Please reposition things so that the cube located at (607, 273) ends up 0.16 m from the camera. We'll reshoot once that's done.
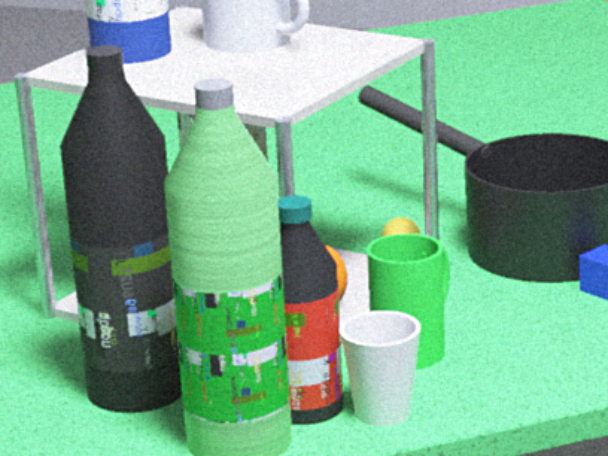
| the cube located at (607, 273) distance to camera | 1.8 m |
